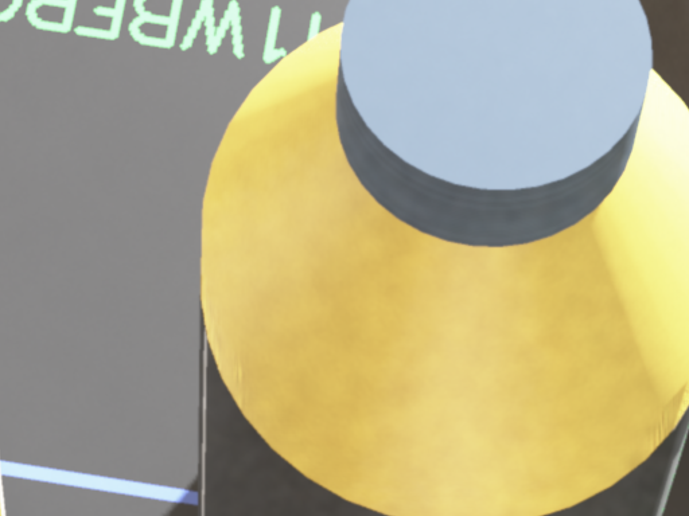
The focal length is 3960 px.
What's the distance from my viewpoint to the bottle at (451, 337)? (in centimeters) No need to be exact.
40

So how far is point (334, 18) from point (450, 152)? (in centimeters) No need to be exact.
16

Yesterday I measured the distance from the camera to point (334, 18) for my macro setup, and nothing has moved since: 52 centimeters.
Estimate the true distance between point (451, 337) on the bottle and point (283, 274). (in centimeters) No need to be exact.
2

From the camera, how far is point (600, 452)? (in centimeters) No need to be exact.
40

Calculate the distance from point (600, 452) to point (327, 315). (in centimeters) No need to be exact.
3

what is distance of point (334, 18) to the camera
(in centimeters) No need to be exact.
52

